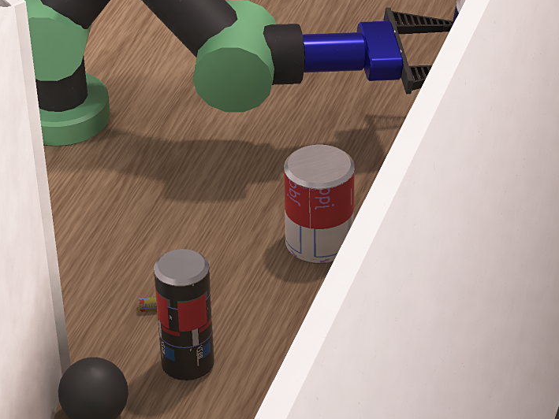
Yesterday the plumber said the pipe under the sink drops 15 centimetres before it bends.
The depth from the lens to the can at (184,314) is 175 centimetres.
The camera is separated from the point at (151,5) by 198 centimetres.
